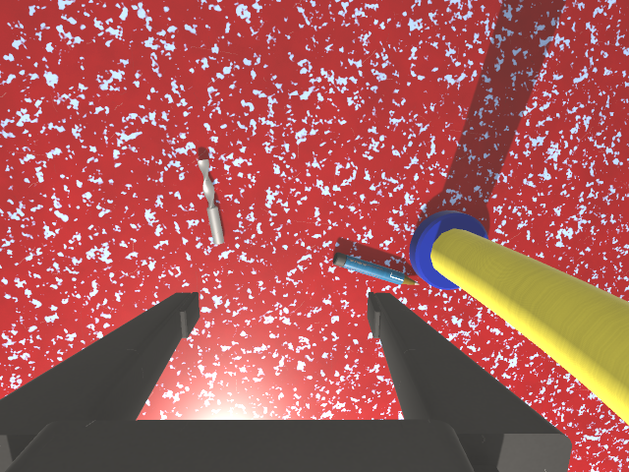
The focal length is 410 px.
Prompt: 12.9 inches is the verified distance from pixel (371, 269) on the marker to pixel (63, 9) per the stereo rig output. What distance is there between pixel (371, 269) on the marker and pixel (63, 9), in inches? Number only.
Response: 12.9

